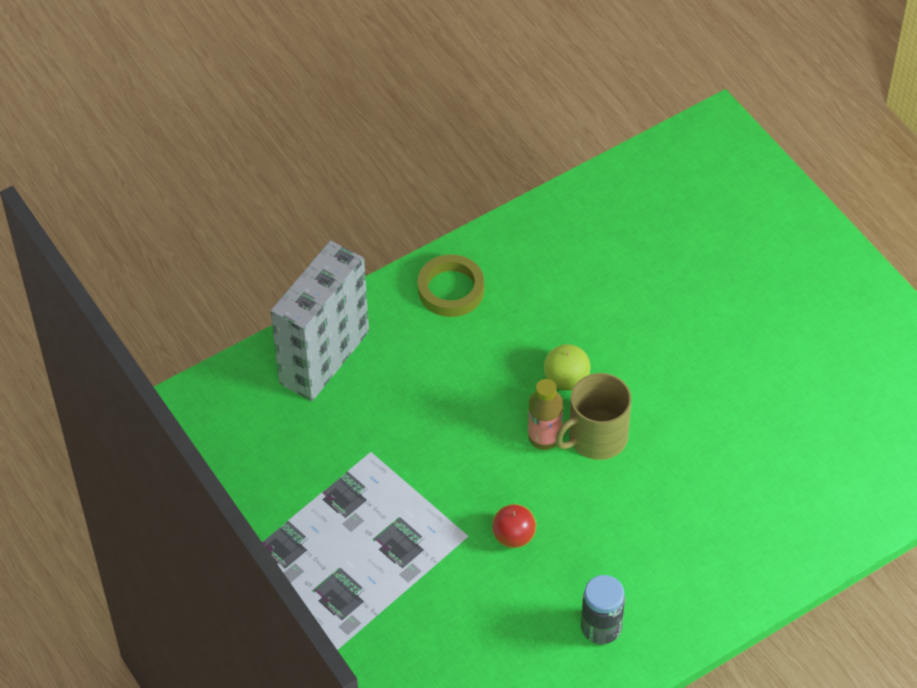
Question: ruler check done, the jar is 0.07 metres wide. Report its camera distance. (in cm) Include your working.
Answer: True size: about 7.0 cm, as given
Opposite edges: (581, 608), (623, 611)
Size in pixels = sqrt((623 - 581)^2 + (611 - 608)^2) = 42 px
Focal length: about 2450 px
Distance from the camera = focal length * true size / size in pixels = 2450 * 7.0 / 42 = 408.3 cm
